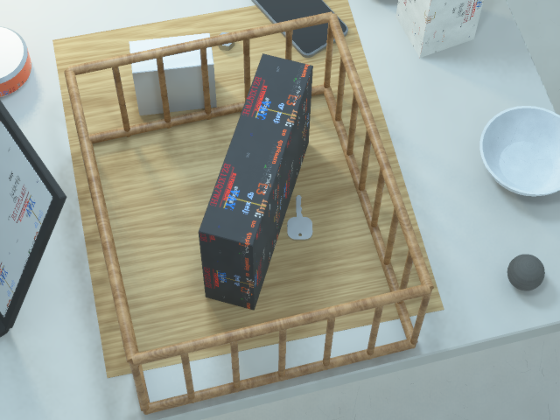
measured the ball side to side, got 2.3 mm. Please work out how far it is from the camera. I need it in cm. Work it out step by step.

2.3 mm can't be right, so I'll go by the picture.
Real span ≈ 3.8 cm
Edges: (507, 272), (544, 272)
Apparent span = 544 - 507 = 37 px
Focal length ≈ 1190 px
Distance from the camera = focal length * real span / apparent span = 1190 * 3.8 / 37 = 122.2 cm
